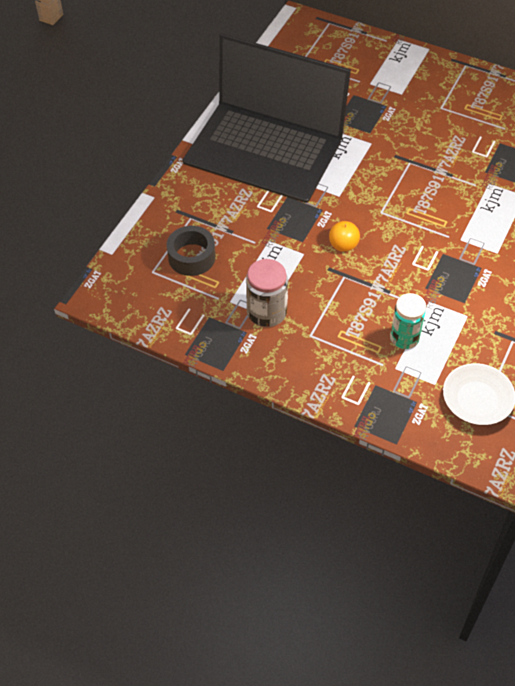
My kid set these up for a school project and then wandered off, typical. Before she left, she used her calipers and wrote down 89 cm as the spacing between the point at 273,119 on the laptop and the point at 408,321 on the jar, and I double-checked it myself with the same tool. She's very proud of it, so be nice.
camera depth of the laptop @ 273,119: 310 cm
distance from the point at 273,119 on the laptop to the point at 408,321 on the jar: 89 cm
